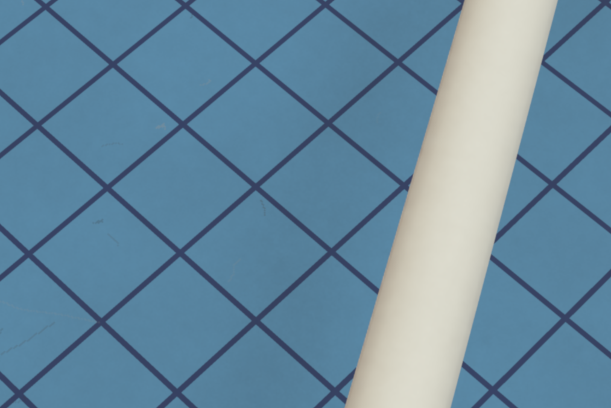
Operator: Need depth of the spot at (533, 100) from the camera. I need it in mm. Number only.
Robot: 593
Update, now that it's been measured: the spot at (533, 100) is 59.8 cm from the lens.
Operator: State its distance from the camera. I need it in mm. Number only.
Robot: 598
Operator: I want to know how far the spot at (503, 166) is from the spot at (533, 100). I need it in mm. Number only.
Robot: 266
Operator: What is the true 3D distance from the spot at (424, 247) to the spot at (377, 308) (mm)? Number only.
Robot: 14
